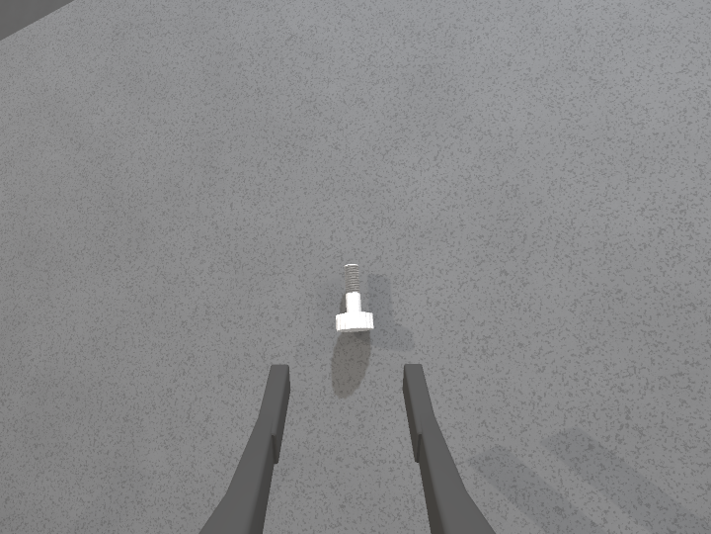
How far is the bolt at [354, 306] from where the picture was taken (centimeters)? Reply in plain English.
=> The bolt at [354, 306] sits 23.5 centimetres from the camera.
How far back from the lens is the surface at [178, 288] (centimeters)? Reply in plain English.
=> The scene depth at the surface at [178, 288] is 27.8 centimetres.
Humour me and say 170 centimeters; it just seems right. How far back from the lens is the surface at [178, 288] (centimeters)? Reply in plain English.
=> The surface at [178, 288] has a depth from the camera of 27.8 centimetres.
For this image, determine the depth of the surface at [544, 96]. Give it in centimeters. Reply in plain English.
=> Measured from the camera, the surface at [544, 96] is 24.7 centimetres away.
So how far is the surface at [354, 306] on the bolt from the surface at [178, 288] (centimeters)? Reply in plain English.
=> Straight-line distance, the surface at [354, 306] on the bolt to the surface at [178, 288]: 11.6 centimetres.
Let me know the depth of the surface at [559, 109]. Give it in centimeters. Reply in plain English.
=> The distance between the lens and the surface at [559, 109] is 24.3 centimetres.
